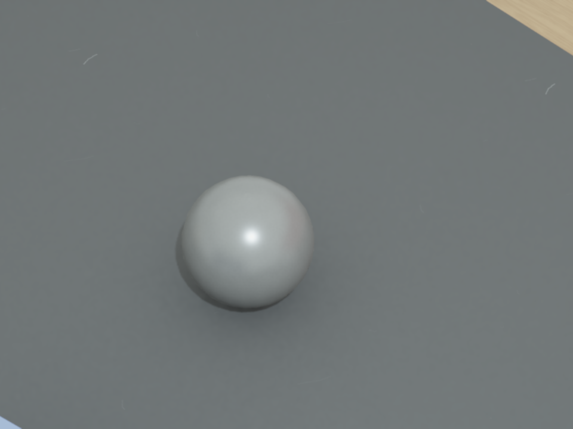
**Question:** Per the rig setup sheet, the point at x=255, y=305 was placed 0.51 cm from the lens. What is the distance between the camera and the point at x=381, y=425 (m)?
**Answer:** Depth: 0.486m.

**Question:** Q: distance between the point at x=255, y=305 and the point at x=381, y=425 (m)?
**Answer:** About 0.073m, straight-line.

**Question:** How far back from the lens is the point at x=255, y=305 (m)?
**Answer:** It looks closer to 0.506m, so I'd double-check that 0.51 cm.

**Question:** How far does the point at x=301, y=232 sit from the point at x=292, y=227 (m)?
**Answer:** 0.005m

